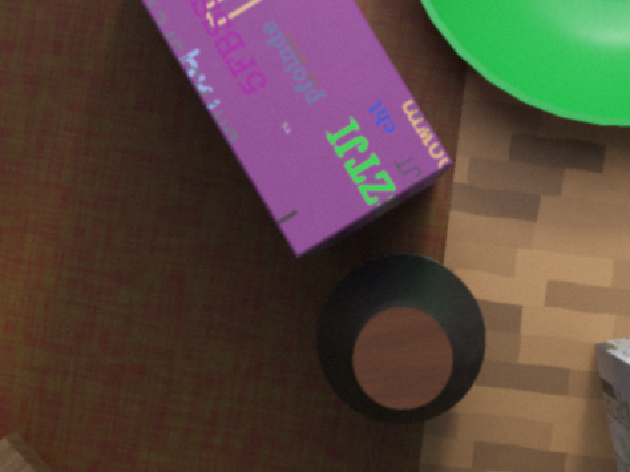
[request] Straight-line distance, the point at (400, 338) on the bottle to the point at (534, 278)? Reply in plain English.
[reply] The 3D distance between the point at (400, 338) on the bottle and the point at (534, 278) comes to 23.9 cm.
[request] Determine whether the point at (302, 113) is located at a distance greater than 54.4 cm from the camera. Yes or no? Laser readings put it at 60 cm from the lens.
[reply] Yes.
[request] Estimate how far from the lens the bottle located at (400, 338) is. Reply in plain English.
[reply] Measured from the camera, the bottle located at (400, 338) is 57.6 cm away.
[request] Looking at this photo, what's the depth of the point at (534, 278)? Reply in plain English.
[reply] The camera is separated from the point at (534, 278) by 82.5 cm.
